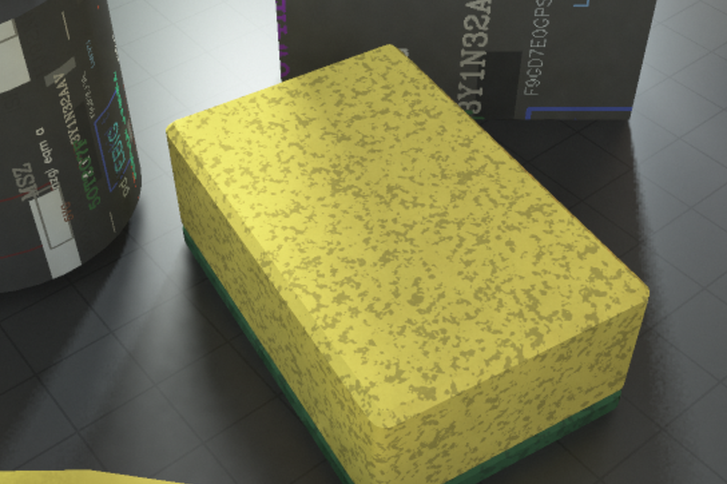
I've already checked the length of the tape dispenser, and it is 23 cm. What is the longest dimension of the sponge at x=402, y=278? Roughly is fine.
10 cm
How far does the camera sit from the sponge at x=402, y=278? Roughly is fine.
21 cm
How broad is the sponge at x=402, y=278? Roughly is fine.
7 cm
